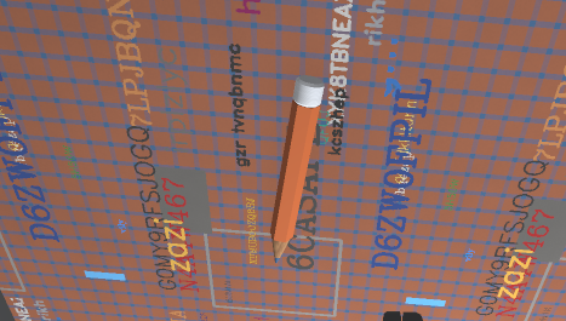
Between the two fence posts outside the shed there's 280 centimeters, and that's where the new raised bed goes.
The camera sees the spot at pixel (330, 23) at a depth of 13.9 centimeters.
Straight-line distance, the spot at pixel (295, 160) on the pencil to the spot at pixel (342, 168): 2.3 centimeters.
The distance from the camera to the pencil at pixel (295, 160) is 15.7 centimeters.
